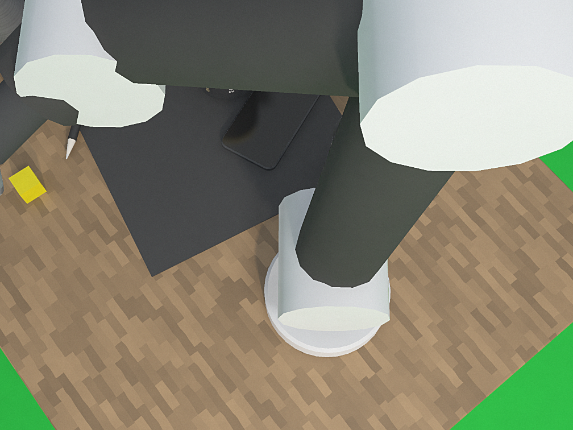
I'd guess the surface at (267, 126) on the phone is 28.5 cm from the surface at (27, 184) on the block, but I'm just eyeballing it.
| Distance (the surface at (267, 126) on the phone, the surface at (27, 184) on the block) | 29.9 cm |
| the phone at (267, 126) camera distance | 97.3 cm |
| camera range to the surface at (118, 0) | 51.2 cm |
